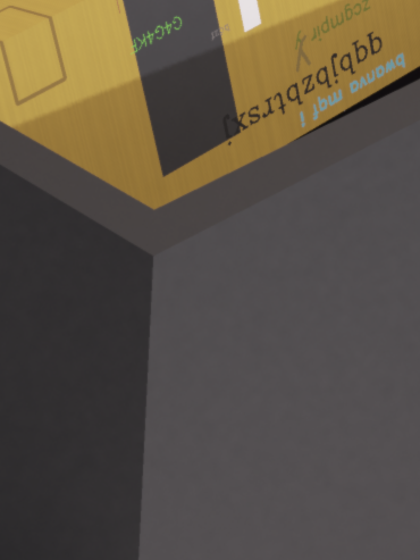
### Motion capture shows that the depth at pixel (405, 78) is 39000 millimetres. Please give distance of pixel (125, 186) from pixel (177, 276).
106 millimetres

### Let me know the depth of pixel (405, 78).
About 722 millimetres, going by the photo. Is 39000 millimetres a typo?

